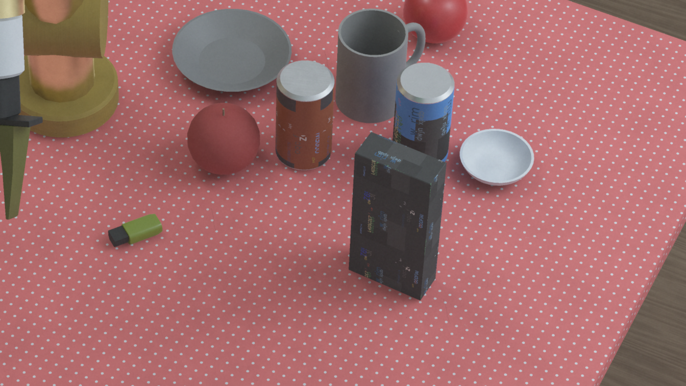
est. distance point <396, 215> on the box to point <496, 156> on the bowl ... 27 cm
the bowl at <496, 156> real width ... 9 cm
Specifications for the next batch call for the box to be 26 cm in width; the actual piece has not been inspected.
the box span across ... 10 cm
